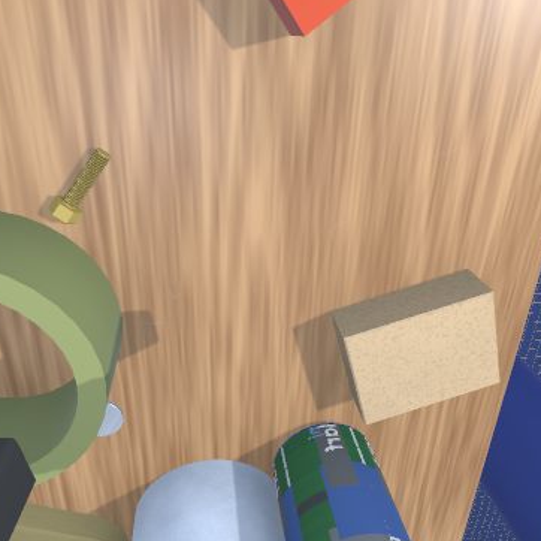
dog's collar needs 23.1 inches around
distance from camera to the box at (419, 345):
8.7 inches
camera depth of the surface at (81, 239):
8.4 inches
